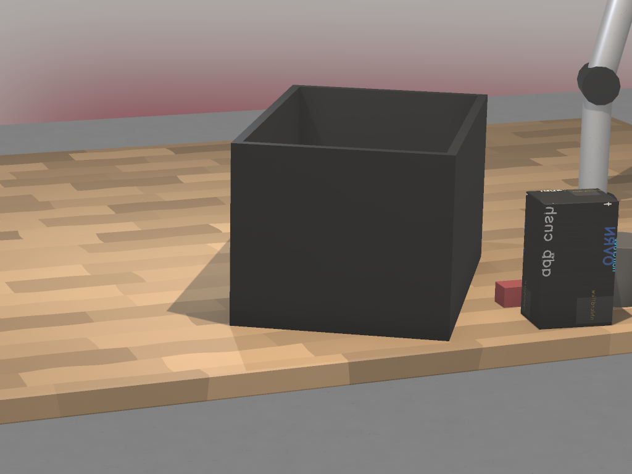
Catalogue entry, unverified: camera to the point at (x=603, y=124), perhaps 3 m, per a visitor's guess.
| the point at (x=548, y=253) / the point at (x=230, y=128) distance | 4.58 m |
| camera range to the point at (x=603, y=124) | 2.81 m |
